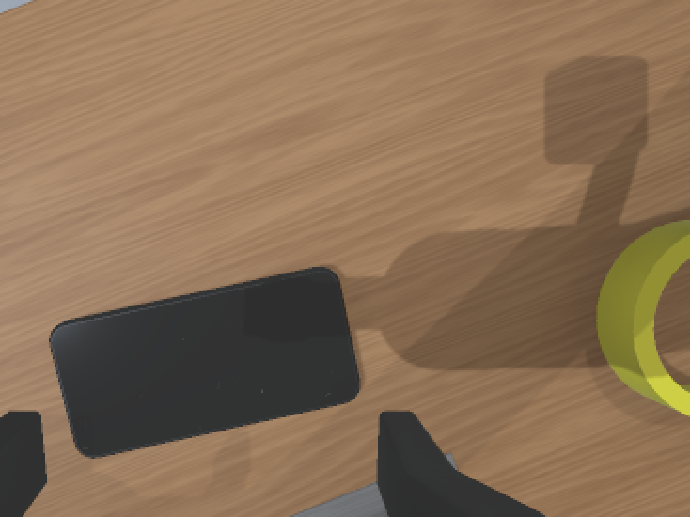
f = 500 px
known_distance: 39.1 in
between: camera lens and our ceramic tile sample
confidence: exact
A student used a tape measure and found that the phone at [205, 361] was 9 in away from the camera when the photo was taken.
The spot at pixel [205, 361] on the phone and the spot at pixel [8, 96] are 6.1 in apart.
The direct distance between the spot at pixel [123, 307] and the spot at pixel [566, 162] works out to 9 in.
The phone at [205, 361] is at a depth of 9 in.
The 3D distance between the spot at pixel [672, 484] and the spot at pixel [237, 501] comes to 8.9 in.
